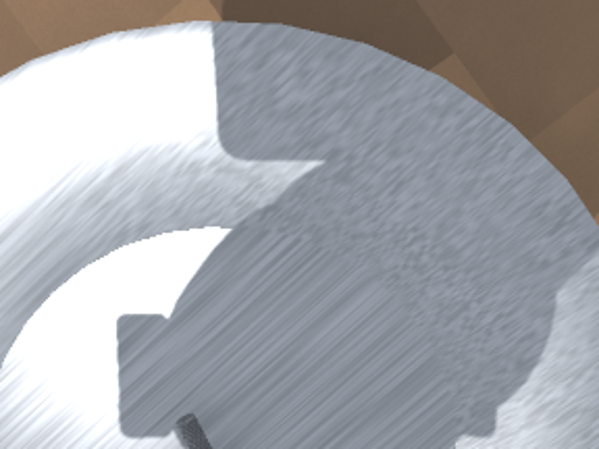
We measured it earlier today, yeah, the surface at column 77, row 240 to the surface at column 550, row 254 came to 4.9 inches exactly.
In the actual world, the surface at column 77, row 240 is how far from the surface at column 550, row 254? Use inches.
4.9 inches
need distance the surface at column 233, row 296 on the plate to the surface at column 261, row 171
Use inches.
Roughly 1.4 inches
